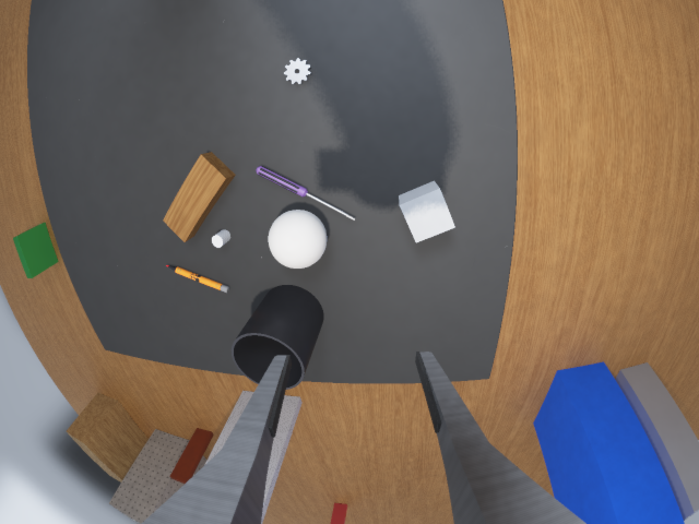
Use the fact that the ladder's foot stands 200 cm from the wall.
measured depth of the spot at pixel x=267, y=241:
38.4 cm
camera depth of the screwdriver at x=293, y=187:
33.7 cm
